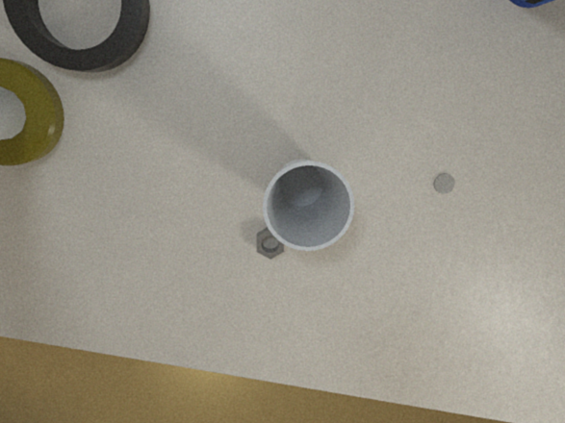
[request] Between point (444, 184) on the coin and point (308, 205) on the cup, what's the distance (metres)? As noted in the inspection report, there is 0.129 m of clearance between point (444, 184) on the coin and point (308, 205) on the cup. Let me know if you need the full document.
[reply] 0.129 m
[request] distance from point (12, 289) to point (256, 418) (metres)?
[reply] about 1.231 m
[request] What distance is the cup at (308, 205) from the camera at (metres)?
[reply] about 0.427 m
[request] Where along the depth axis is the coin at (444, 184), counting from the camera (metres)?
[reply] about 0.428 m
